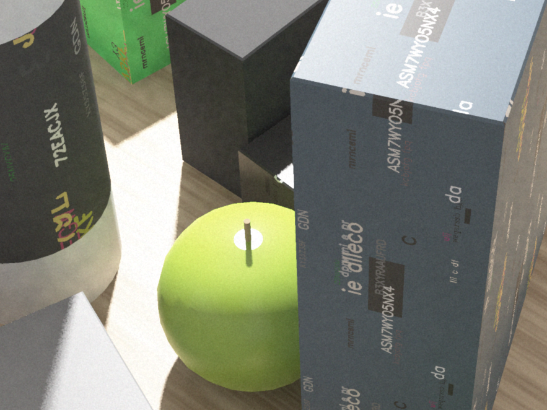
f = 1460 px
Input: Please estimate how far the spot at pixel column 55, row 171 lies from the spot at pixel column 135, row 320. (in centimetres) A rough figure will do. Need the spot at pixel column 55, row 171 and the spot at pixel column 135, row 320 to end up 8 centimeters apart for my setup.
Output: 9 centimeters.
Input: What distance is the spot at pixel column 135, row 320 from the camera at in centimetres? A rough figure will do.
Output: 60 centimeters.
